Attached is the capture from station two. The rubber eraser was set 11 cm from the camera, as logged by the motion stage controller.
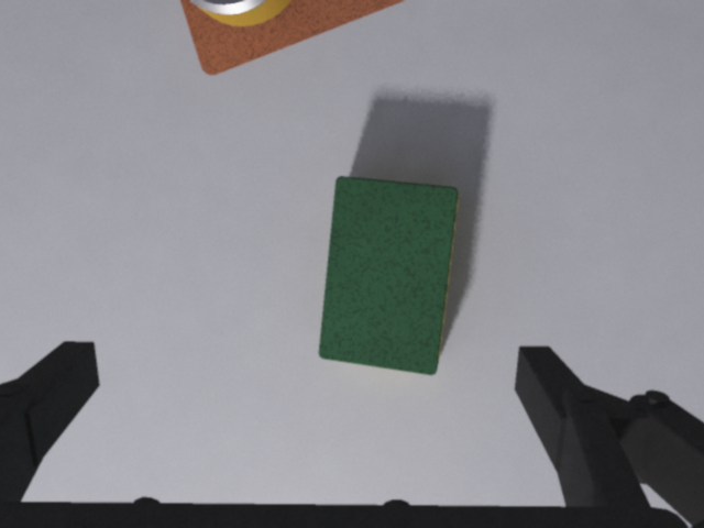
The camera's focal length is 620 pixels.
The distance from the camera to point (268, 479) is 44.2 cm.
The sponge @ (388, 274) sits 37.7 cm from the camera.
